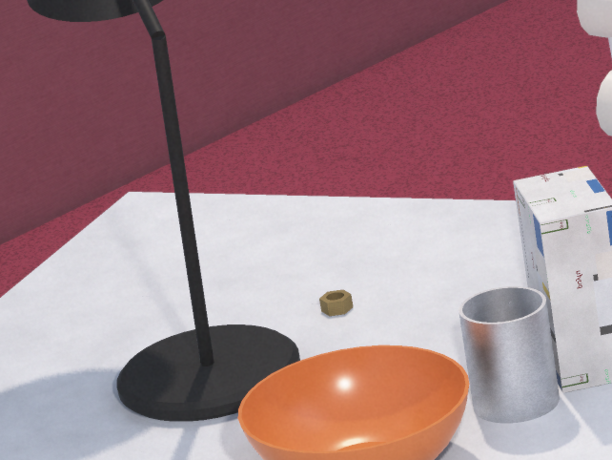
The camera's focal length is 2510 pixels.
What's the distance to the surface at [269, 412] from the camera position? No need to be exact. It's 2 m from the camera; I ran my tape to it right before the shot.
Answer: 2 m.
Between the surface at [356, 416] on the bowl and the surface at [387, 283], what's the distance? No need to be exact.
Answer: 0.3 m.
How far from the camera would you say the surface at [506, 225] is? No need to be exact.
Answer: 2.4 m.
